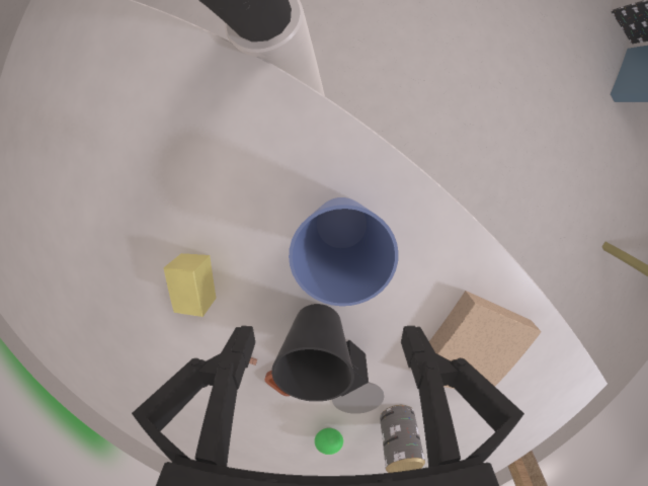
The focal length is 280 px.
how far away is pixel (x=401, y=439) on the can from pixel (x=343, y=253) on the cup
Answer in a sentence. The distance from pixel (x=343, y=253) on the cup to pixel (x=401, y=439) on the can is 326 millimeters.
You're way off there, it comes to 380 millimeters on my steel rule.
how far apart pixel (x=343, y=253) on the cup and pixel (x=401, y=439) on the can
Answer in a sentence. The segment joining pixel (x=343, y=253) on the cup and pixel (x=401, y=439) on the can has a length of 380 millimeters.
